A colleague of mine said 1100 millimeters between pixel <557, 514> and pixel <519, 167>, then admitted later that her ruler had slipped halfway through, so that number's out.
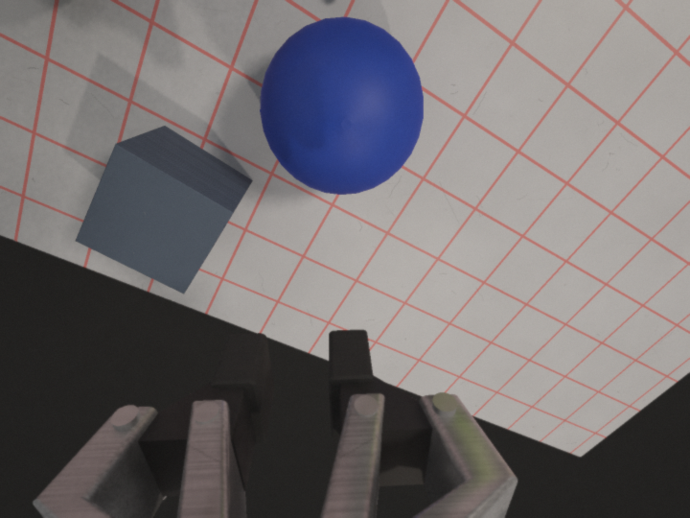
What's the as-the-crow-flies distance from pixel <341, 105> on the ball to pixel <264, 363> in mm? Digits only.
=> 84
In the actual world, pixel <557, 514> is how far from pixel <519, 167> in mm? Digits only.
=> 2127
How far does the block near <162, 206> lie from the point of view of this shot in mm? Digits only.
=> 151
